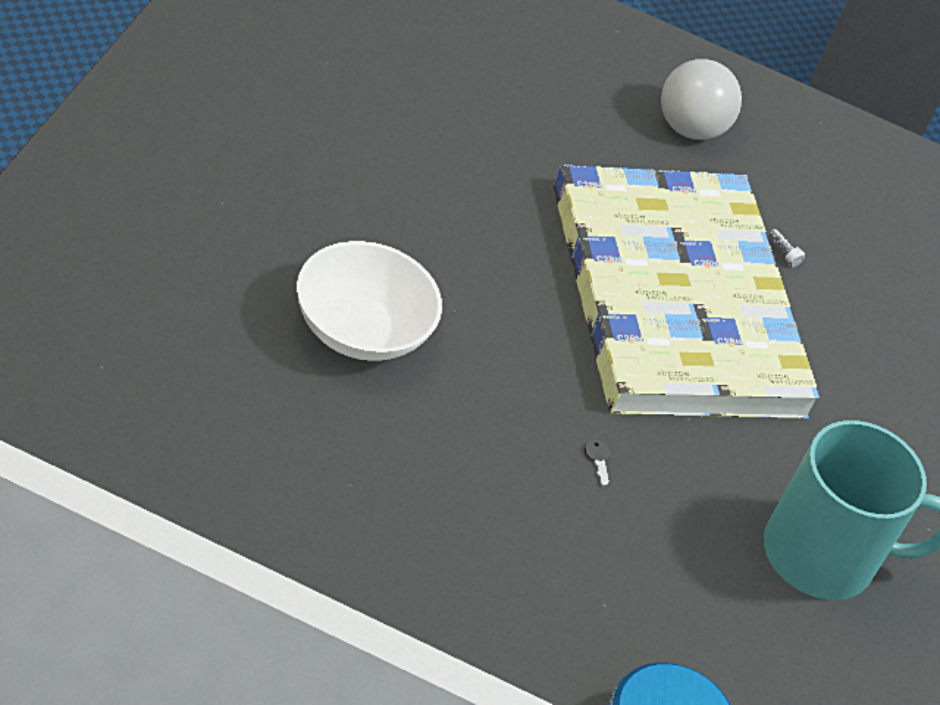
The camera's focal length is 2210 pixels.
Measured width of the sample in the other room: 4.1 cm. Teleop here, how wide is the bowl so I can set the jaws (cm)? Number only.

10

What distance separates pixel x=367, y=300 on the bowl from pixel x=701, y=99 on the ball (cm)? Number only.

35

